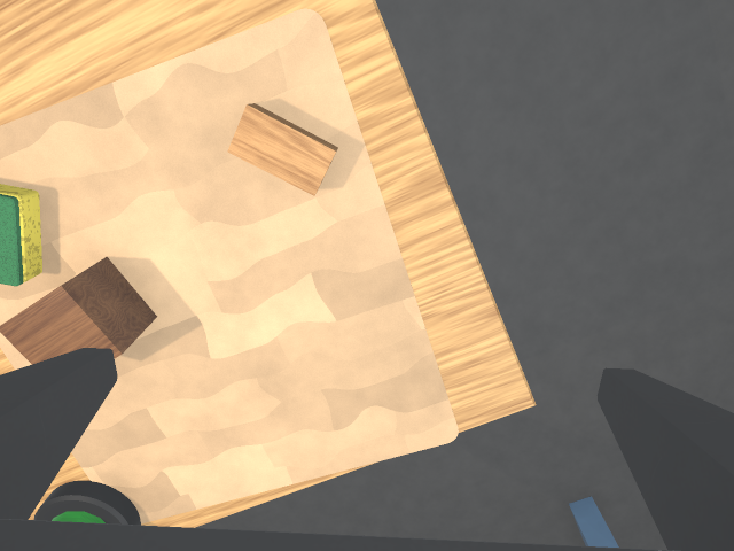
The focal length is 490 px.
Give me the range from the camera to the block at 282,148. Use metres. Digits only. 0.32
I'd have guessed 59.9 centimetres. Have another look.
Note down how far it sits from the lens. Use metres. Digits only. 0.32
